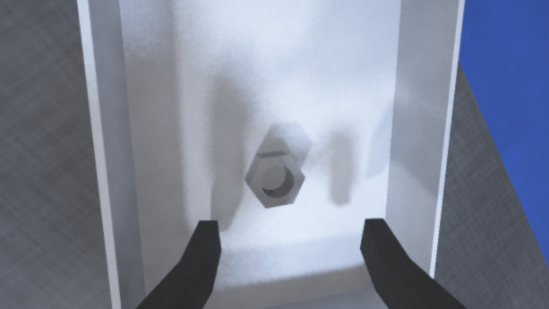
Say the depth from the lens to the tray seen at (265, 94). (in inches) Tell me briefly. It's 5.4 inches away.
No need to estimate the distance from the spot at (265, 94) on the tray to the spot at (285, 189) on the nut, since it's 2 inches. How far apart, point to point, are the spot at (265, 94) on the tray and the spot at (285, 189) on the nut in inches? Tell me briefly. It comes to 2 inches.
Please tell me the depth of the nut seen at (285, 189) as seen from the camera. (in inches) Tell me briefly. The camera is 5.6 inches from the nut seen at (285, 189).
